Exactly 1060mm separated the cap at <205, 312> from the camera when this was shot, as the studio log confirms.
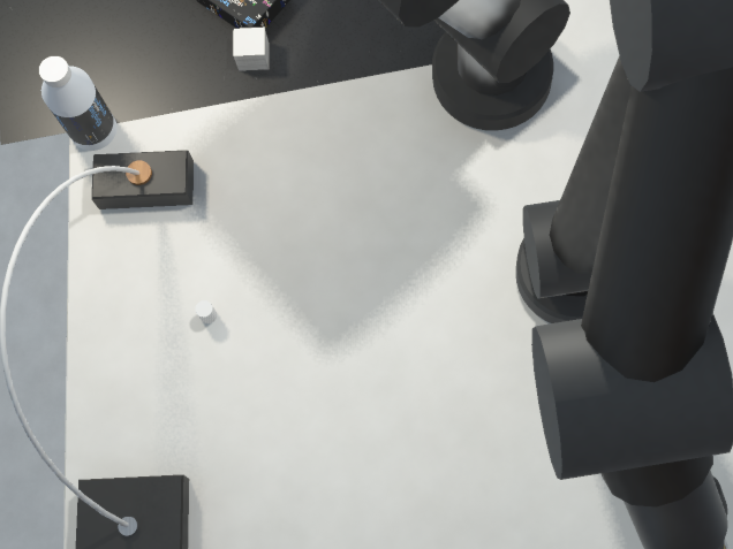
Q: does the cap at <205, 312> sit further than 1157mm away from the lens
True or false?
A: False.
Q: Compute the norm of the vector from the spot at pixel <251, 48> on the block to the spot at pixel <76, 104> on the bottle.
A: 171mm.
